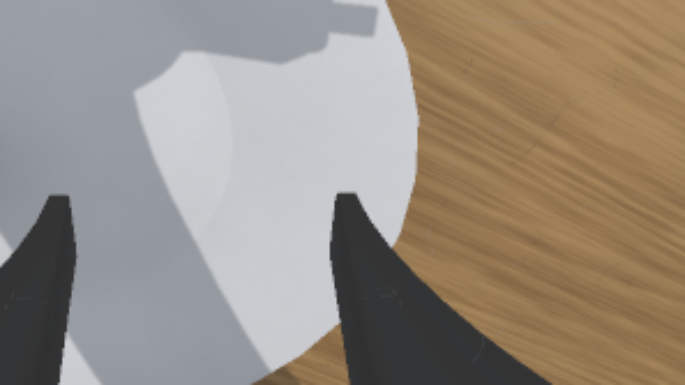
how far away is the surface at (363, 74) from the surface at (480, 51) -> 3.8 cm
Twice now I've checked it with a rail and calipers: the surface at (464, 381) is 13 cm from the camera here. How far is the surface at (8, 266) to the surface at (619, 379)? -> 27.9 cm
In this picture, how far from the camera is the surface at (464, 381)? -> 13 cm
